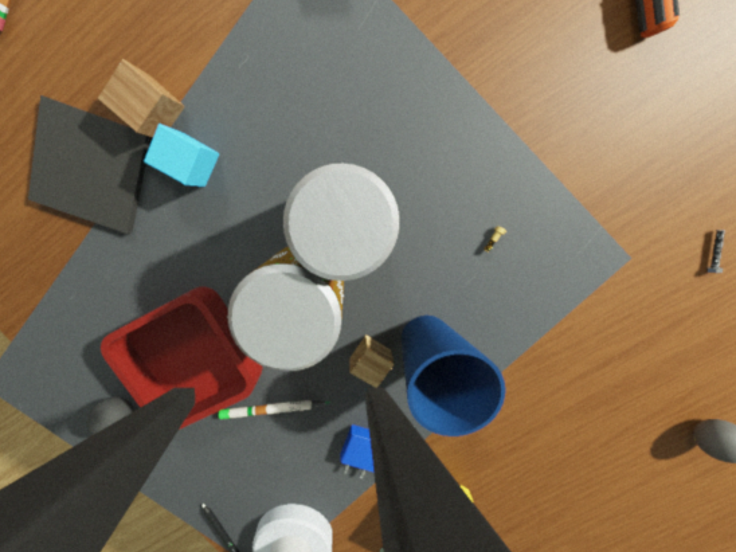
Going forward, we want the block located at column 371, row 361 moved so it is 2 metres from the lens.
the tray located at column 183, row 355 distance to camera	0.317 metres
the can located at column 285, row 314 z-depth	0.202 metres
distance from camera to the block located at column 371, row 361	0.301 metres
